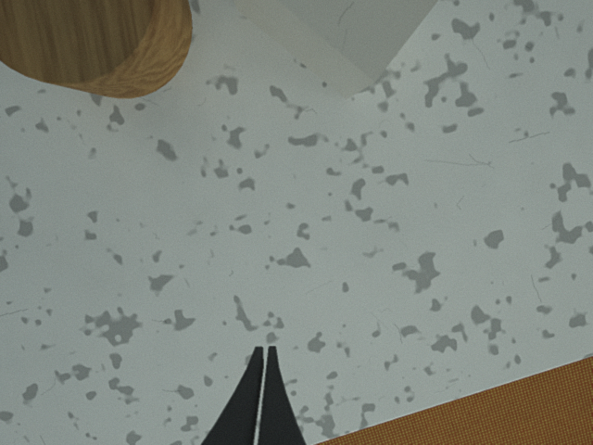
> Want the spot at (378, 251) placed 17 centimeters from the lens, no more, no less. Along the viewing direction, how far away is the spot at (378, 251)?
19.1 centimeters
